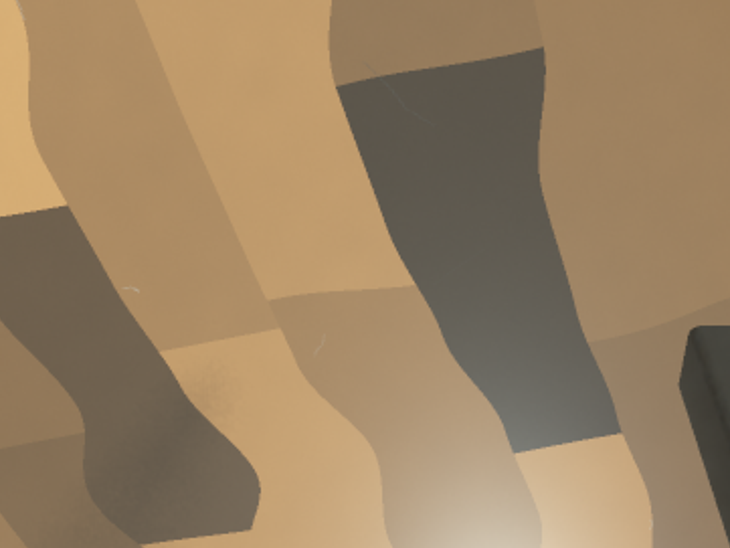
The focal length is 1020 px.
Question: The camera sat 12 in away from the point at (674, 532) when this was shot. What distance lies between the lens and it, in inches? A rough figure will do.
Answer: 12 in

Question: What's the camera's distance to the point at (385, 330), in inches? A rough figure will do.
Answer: 10 in

